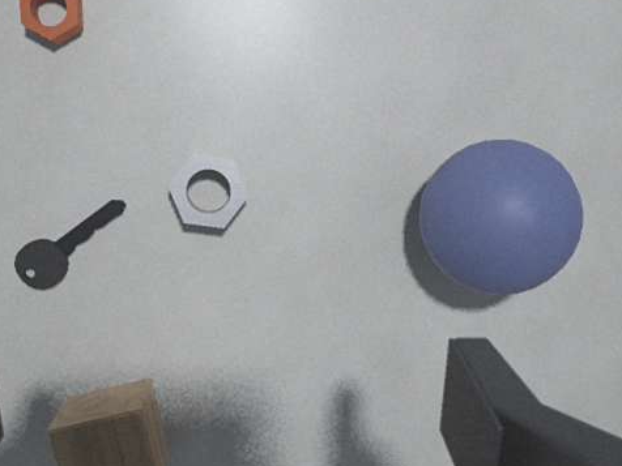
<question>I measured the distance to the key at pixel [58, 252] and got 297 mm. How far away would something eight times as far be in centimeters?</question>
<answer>237.6</answer>
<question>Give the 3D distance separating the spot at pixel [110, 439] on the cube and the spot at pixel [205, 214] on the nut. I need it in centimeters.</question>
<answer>10.8</answer>
